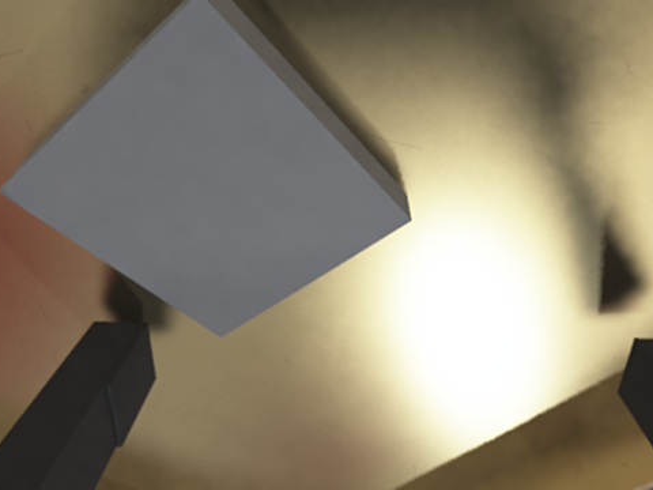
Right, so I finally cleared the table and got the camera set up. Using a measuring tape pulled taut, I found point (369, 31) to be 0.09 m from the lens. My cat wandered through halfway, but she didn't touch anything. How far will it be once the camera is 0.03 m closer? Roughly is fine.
0.06 m

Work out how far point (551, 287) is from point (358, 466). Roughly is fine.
~0.1 m

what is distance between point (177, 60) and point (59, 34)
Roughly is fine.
~0.02 m

